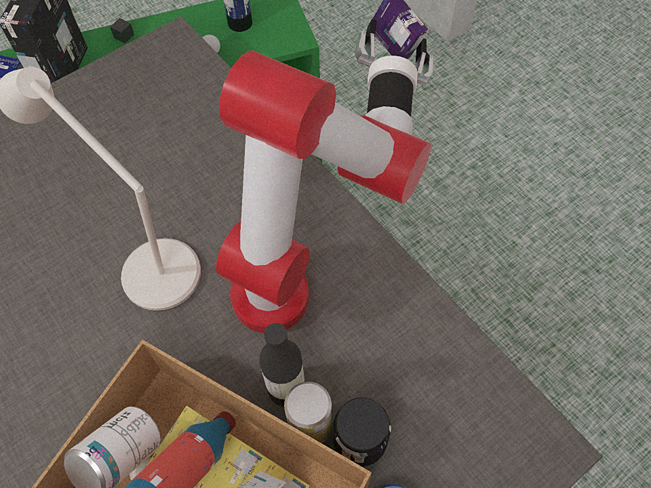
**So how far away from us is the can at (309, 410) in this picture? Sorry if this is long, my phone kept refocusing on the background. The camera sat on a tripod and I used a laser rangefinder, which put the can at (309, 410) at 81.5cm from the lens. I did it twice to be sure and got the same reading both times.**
That's 81.5cm.

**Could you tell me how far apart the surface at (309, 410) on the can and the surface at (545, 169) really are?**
I get 138.5cm.

